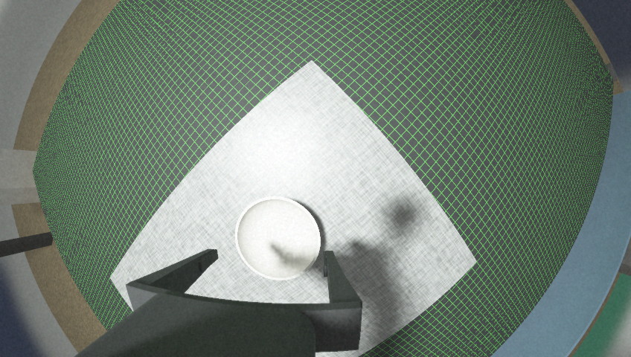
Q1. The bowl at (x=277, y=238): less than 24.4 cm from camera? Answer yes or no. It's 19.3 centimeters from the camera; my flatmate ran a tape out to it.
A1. Yes

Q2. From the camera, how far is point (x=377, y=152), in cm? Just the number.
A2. 19.1

